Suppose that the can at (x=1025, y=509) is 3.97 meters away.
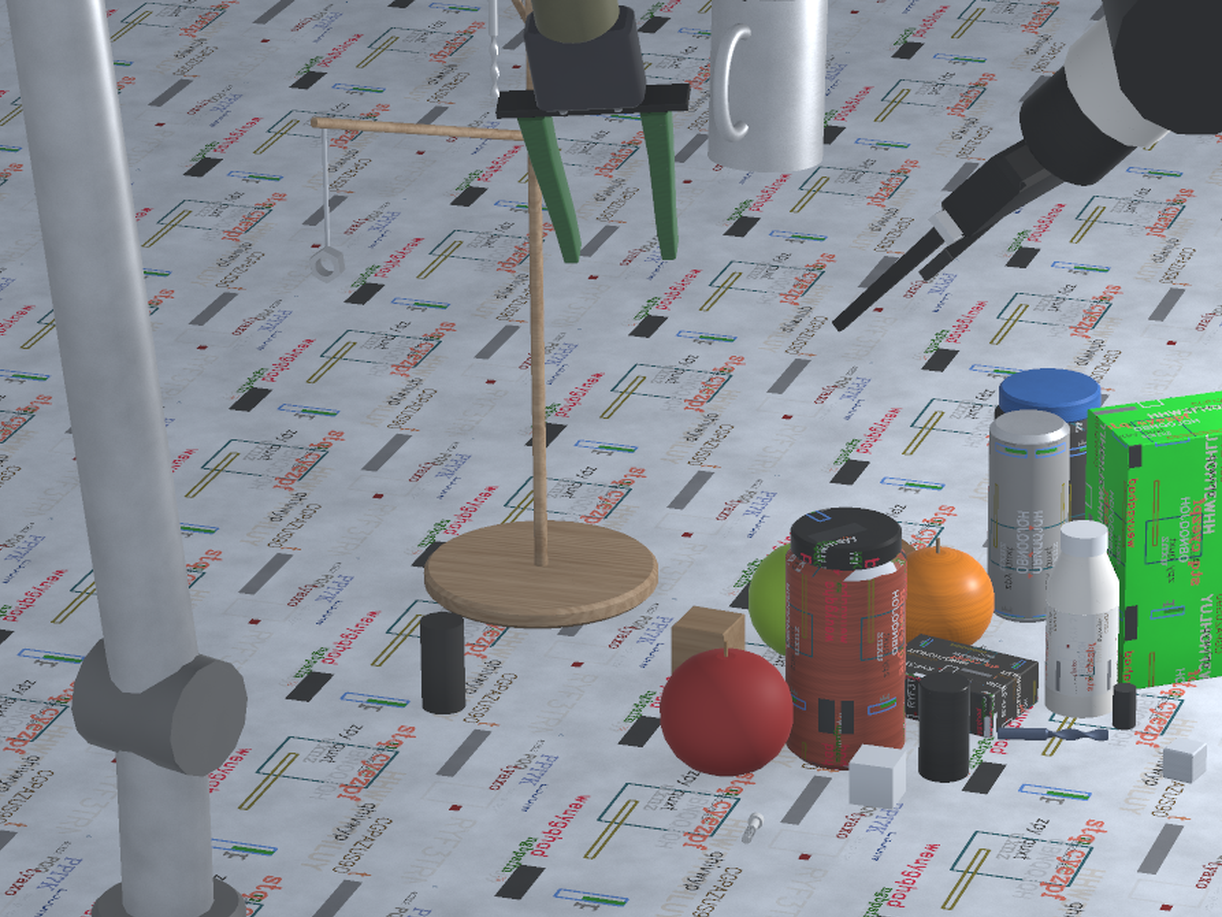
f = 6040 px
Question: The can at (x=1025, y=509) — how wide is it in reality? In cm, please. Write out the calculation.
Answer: Distance: about 397.0 cm (from the question)
Endpoints: (989, 515), (1068, 516)
Apparent size = sqrt((1068 - 989)^2 + (516 - 515)^2) = 79 px
Actual size = distance * apparent size / focal length = 397.0 * 79 / 6040 = 5.2 cm
